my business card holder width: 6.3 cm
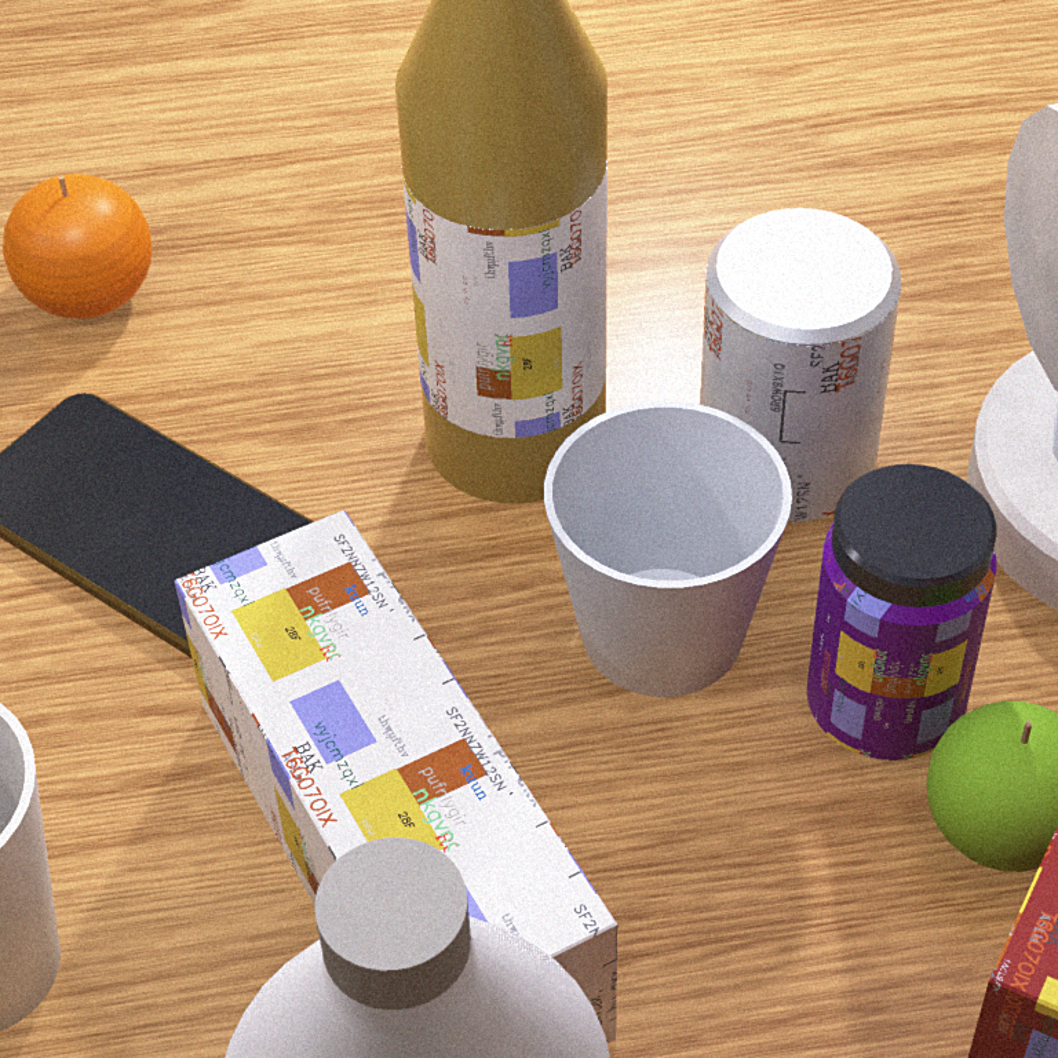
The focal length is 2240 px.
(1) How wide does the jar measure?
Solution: 5.8 cm
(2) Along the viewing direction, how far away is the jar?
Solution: 76.5 cm
